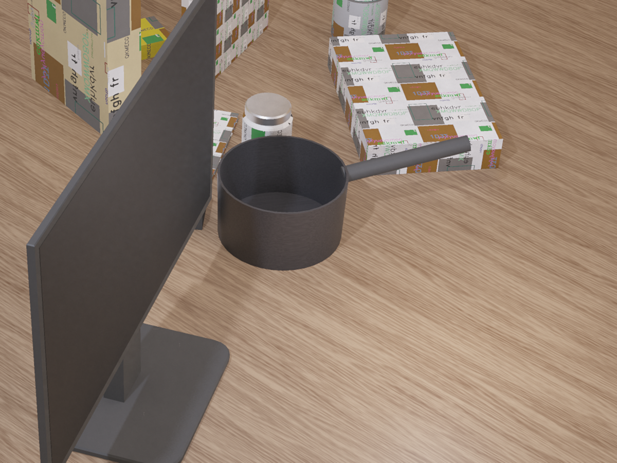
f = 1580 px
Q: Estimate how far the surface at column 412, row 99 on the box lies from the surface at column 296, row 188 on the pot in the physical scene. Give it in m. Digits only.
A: 0.24
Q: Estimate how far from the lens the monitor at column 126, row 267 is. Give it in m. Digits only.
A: 1.67
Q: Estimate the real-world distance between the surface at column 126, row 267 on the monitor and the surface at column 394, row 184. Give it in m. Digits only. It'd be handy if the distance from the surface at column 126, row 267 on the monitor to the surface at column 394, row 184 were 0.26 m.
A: 0.61
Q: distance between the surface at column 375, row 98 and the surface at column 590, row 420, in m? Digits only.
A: 0.63
